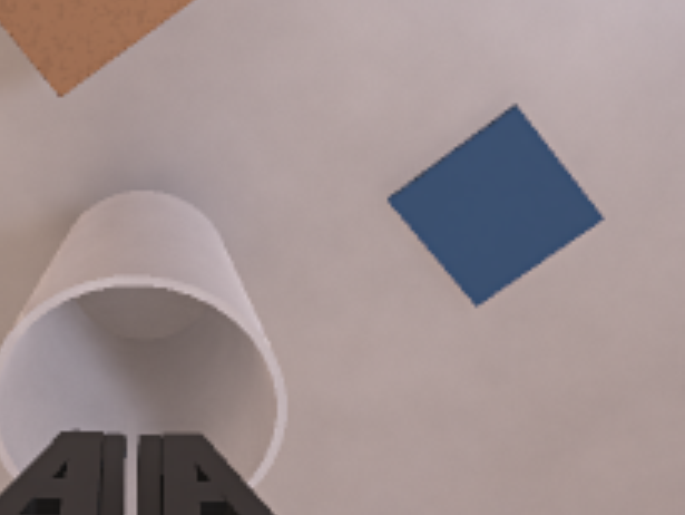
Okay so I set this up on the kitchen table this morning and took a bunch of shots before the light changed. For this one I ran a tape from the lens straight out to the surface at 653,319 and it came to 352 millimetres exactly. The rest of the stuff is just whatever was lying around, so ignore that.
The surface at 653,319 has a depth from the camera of 352 millimetres.
